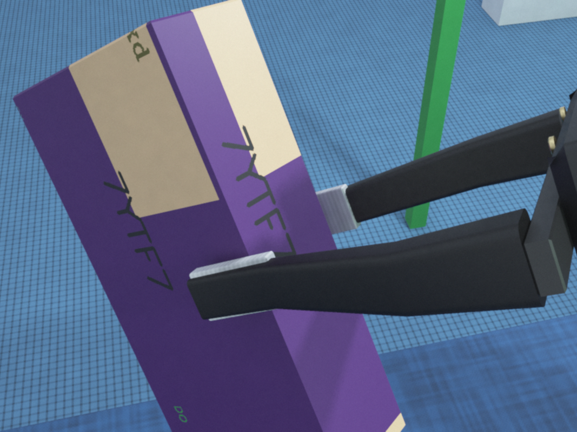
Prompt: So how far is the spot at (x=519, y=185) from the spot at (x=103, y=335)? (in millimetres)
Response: 1157

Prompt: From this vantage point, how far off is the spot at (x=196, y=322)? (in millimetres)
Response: 243

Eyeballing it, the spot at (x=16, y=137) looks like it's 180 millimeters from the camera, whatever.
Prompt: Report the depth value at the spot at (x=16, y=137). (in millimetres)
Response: 2038

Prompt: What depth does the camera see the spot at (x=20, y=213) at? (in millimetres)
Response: 1801

